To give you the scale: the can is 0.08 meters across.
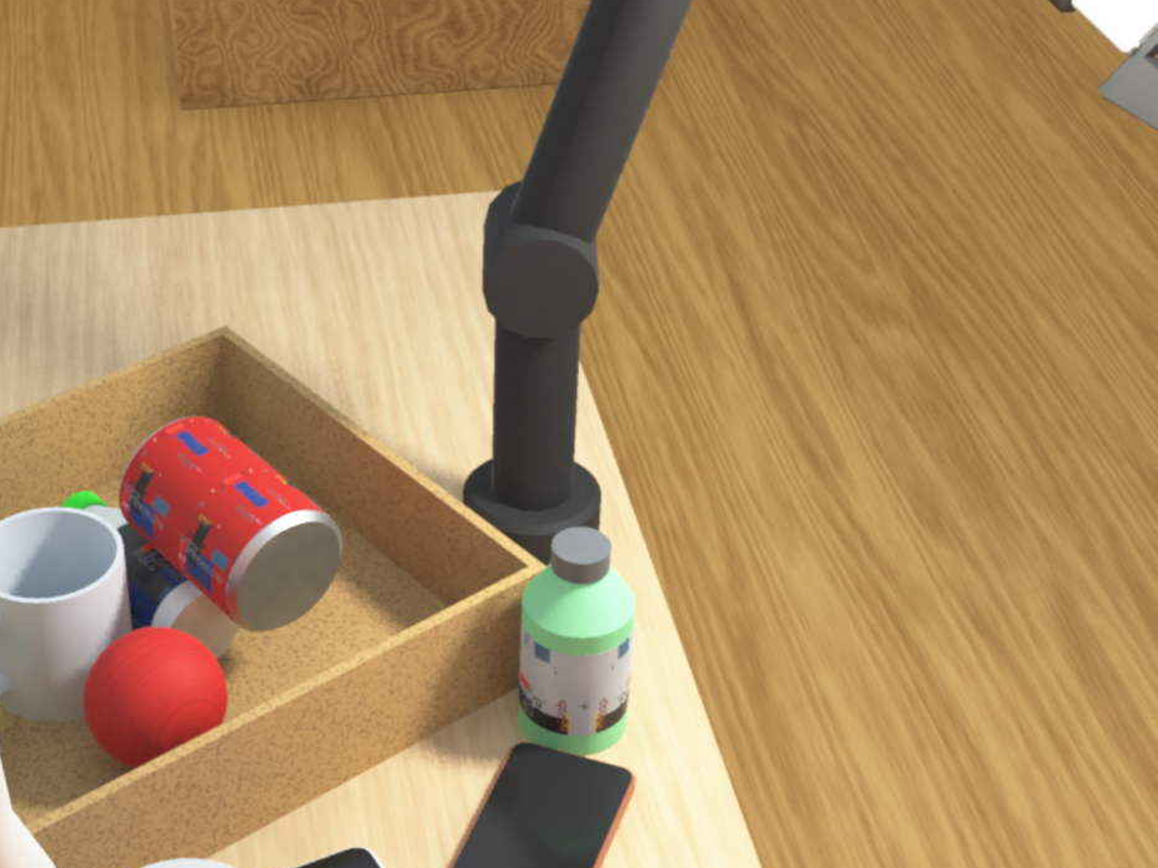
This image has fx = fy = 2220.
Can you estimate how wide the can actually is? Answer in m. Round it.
0.08 meters.
